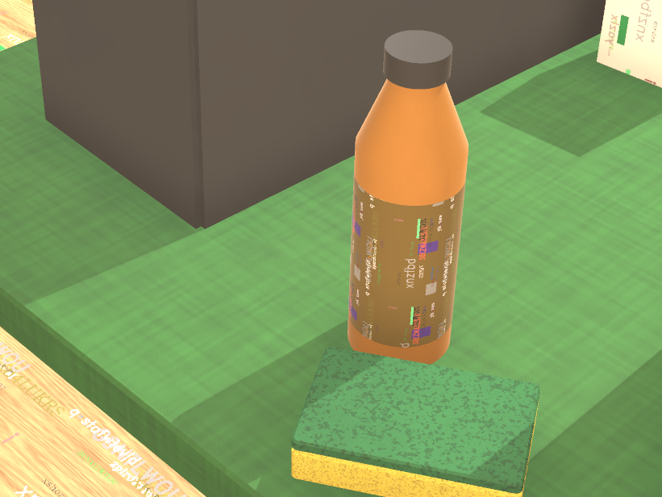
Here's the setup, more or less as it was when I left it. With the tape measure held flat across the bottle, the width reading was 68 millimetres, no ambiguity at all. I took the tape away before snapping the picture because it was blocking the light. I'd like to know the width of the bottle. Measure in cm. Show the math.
True size: about 6.8 cm (from the question)
So the width is 6.8 cm.
